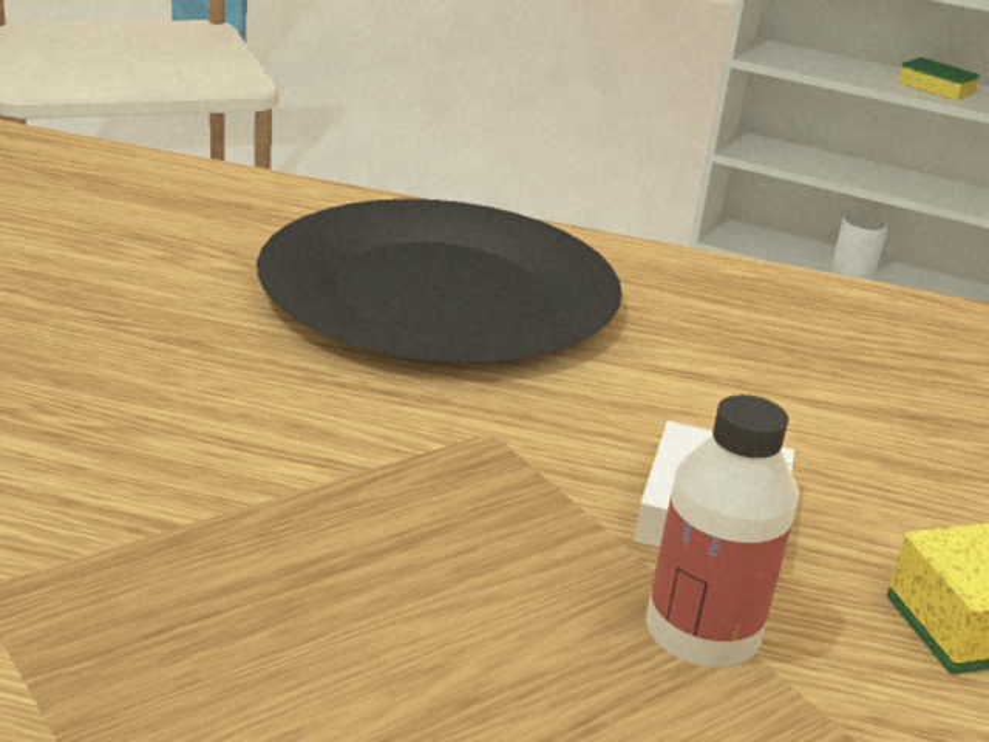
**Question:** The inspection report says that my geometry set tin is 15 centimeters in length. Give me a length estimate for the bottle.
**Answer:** about 12.5 centimeters

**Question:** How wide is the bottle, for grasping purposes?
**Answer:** about 5.3 centimeters

